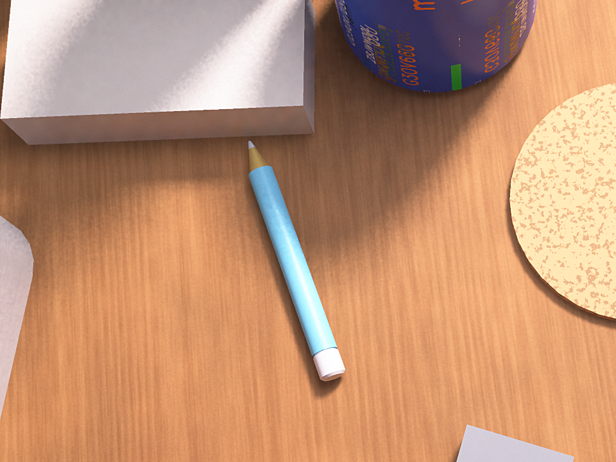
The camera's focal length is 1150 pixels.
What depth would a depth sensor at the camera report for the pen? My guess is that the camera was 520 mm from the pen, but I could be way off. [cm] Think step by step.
Real span: about 10.2 cm
Edge pixels: (248, 141), (334, 379)
Span in the image = sqrt((334 - 248)^2 + (379 - 141)^2) = 253 px
Depth = focal length * real span / span in the image = 1150 * 10.2 / 253 = 46.4 cm
